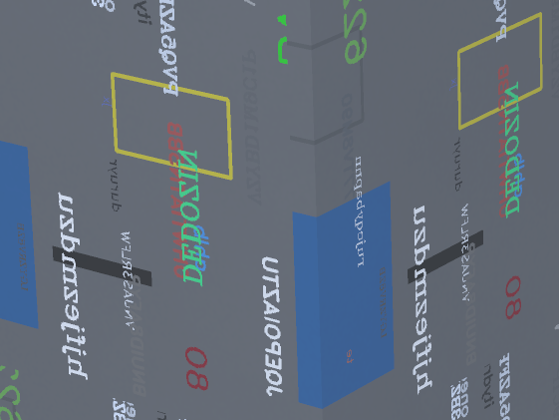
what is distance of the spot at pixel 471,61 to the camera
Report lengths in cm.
about 46.3 centimetres
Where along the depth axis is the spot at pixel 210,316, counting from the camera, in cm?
about 45.8 centimetres
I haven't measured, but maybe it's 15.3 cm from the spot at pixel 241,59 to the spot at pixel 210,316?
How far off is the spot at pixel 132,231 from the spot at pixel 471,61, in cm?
about 4.9 centimetres
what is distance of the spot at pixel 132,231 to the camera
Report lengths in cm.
about 46.2 centimetres
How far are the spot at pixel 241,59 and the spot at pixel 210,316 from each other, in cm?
about 3.6 centimetres
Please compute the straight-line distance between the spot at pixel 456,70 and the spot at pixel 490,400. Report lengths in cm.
about 4.9 centimetres
